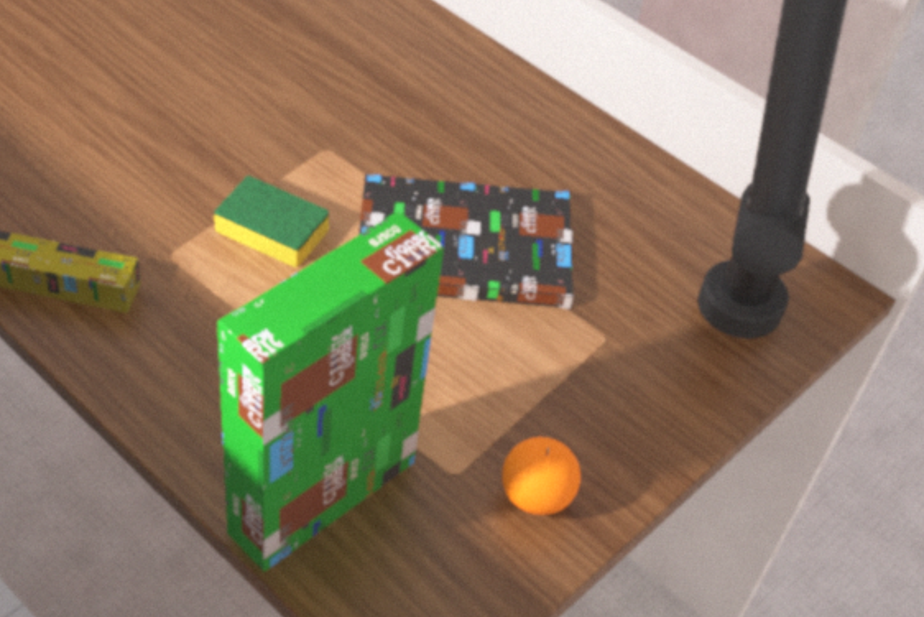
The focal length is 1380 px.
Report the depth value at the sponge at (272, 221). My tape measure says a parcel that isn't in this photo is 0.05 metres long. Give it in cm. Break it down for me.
Real size ≈ 11.7 cm
Endpoints: (225, 199), (318, 241)
Apparent size = √((318 - 225)² + (241 - 199)²) = 102 px
Depth = focal length · real size / apparent size = 1380 · 11.7 / 102 = 158.3 cm
